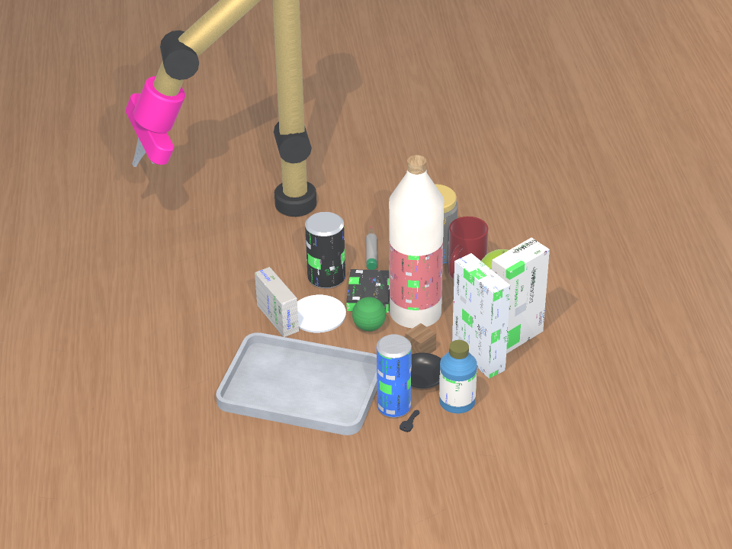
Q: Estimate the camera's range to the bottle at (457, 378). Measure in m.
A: Roughly 2.35m
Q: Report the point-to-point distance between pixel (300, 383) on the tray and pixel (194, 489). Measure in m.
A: Roughly 0.27m
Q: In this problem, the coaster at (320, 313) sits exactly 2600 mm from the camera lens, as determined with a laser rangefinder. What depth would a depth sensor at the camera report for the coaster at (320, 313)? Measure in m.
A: 2.6m
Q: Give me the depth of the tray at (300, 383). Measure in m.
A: Roughly 2.47m
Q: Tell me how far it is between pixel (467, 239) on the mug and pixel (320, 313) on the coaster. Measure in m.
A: Roughly 0.28m
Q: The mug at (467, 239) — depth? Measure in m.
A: Roughly 2.61m
